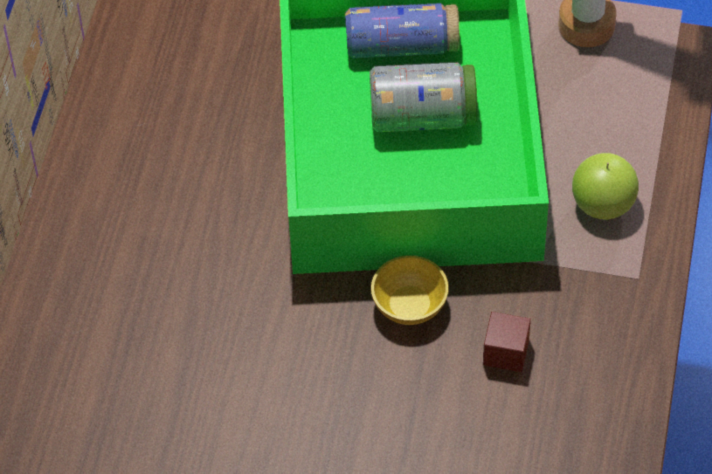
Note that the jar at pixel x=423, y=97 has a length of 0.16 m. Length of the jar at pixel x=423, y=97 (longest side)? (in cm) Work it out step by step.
Real span = 16.0 cm (your figure)
No estimate is needed, so the answer is 16.0 cm.
